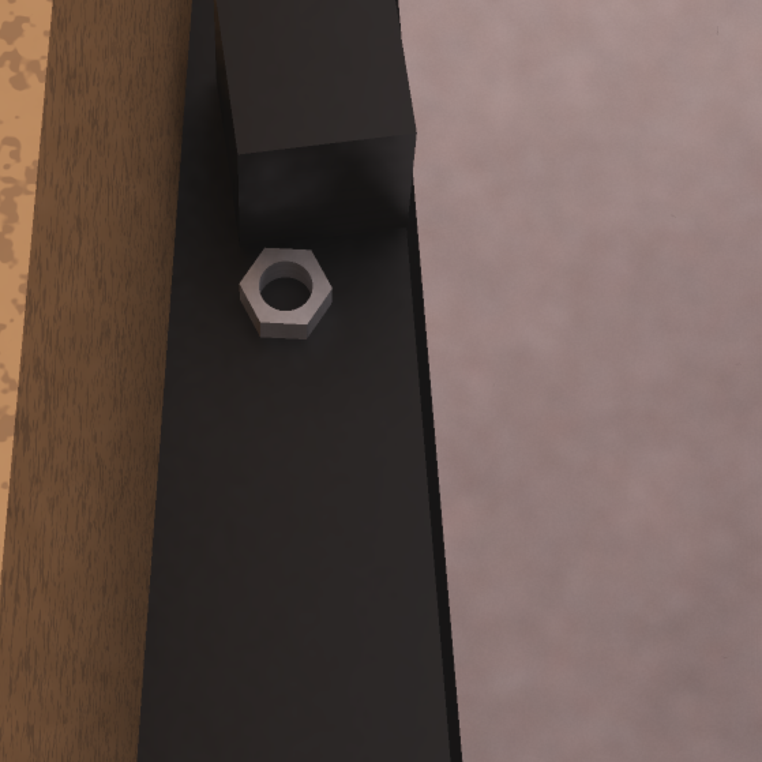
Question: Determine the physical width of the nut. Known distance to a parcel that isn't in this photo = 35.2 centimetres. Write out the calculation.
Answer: Distance ≈ 49.9 cm
Opposite edges: (240, 293), (331, 293)
Apparent size = 331 - 240 = 91 px
Focal length ≈ 3140 px
True size = distance × apparent size / focal length = 49.9 × 91 / 3140 = 1.4 cm
